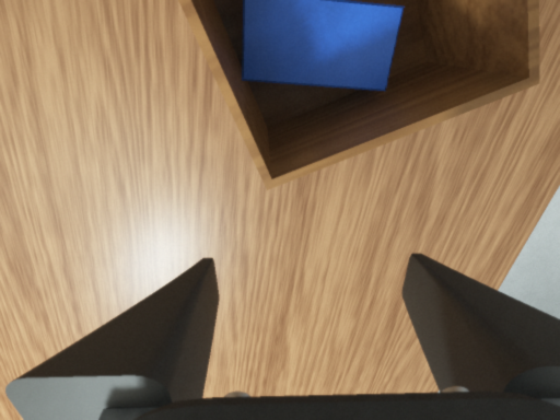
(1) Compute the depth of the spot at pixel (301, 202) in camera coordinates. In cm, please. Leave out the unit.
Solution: 22.7
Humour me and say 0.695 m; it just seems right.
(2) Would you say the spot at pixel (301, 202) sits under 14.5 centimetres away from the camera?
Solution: No.
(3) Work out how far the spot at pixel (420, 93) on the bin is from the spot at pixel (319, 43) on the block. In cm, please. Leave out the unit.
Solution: 5
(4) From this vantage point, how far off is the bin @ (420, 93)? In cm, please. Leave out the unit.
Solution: 14.4
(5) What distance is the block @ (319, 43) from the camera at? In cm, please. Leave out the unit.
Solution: 14.5
